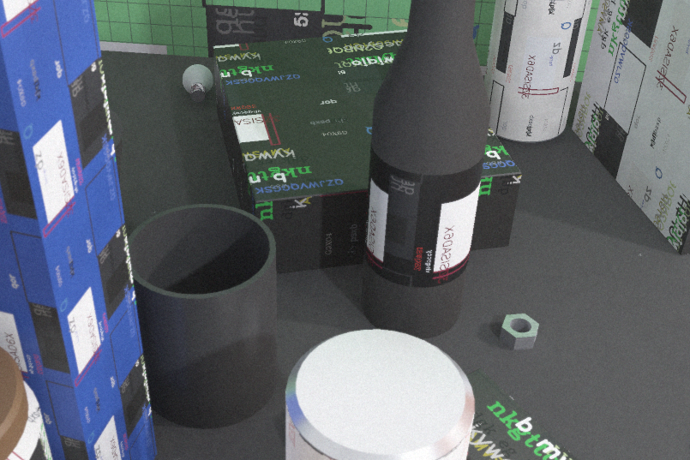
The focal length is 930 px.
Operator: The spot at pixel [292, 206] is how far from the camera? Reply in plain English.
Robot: 55.7 cm, roughly.
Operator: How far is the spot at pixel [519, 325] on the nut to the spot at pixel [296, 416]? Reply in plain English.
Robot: The distance is about 23.2 cm.
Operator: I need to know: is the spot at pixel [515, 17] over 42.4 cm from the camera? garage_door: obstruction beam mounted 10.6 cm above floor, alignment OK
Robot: Yes
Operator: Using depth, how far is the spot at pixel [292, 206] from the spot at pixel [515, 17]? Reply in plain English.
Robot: I get 22.7 cm.
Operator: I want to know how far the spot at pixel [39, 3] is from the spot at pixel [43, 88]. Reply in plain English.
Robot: Around 2.7 cm.
